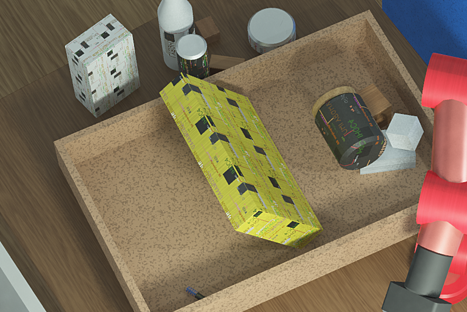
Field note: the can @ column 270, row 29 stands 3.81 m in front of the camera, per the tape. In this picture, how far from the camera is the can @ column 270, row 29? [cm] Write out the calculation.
Distance from the camera = 381.0 cm (from the question)
No estimate is needed, so the answer is 381.0 cm.
